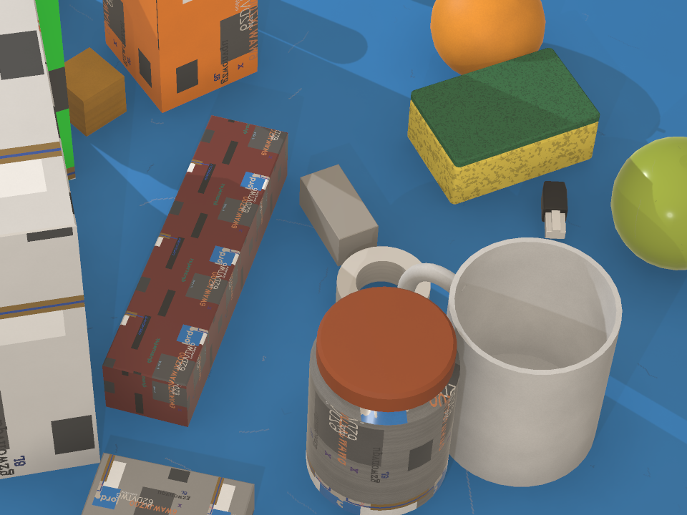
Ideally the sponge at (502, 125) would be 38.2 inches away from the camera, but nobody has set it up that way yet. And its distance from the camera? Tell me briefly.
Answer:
The scene depth at the sponge at (502, 125) is 48.6 inches.
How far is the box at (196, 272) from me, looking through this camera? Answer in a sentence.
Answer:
The z-distance from the camera to the box at (196, 272) is 45.5 inches.
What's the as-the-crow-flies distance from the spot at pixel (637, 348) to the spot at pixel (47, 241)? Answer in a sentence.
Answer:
A string stretched from the spot at pixel (637, 348) to the spot at pixel (47, 241) would measure 14.9 inches.
